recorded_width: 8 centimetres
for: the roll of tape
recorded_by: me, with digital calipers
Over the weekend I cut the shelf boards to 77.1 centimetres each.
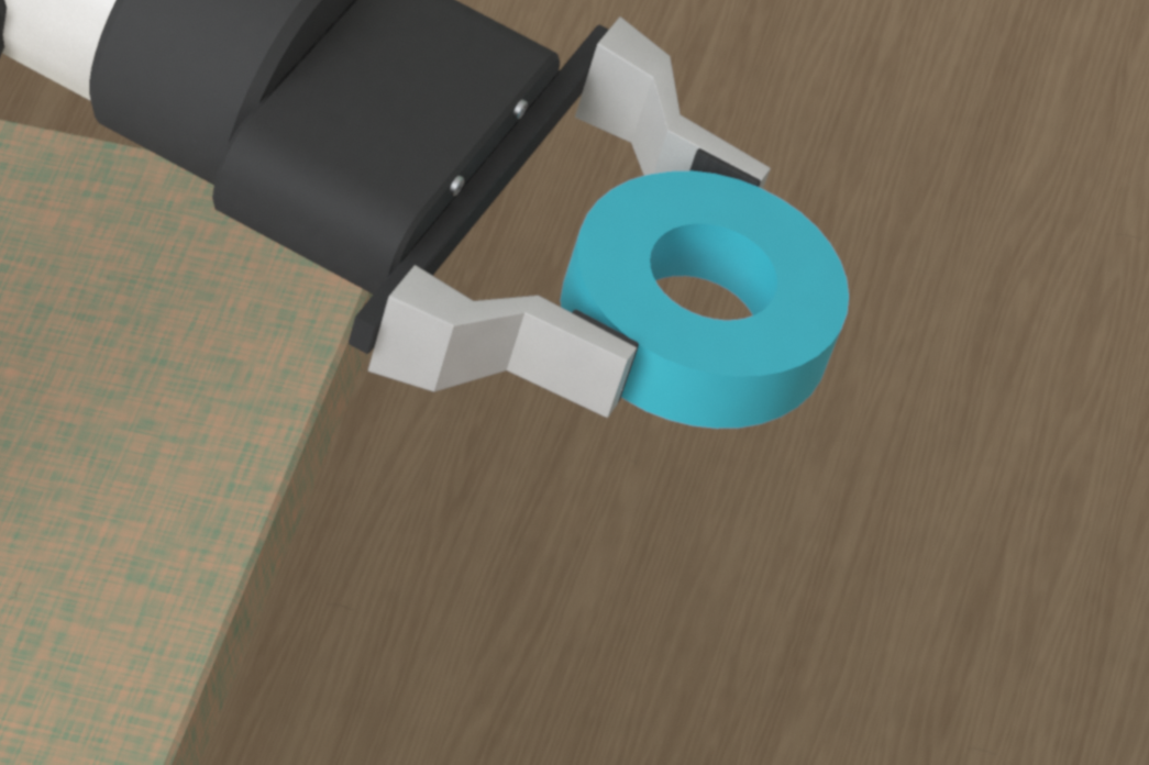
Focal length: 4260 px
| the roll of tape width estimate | 8 centimetres |
